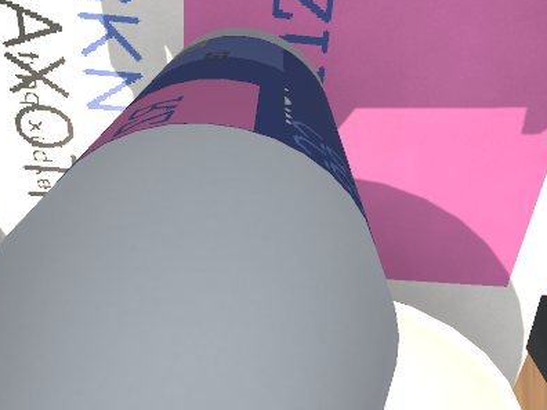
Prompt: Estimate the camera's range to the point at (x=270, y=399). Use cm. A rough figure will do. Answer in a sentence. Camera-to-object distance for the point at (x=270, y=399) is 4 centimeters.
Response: The z-distance from the camera to the point at (x=270, y=399) is 4 centimeters.

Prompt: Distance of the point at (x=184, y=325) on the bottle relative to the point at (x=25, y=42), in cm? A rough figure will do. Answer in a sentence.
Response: The segment joining the point at (x=184, y=325) on the bottle and the point at (x=25, y=42) has a length of 14 centimeters.

